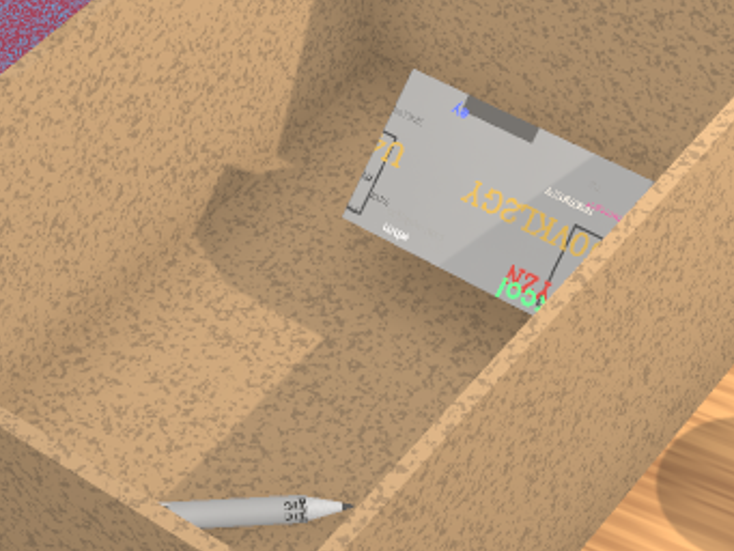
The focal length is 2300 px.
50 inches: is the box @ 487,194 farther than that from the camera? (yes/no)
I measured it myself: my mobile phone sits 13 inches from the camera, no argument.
No.
